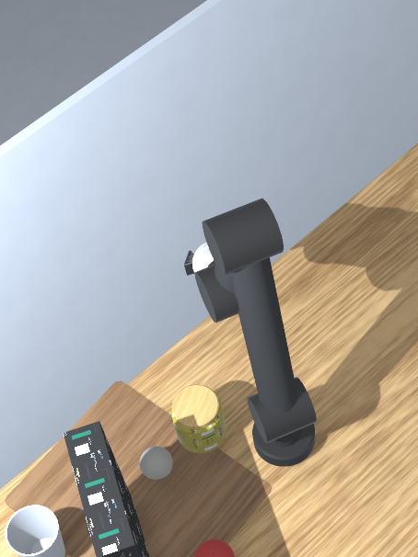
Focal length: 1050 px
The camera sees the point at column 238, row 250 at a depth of 144 cm.
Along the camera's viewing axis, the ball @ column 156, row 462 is 176 cm out.
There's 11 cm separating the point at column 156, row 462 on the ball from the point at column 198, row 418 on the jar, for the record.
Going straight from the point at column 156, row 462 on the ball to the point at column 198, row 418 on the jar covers 11 cm.
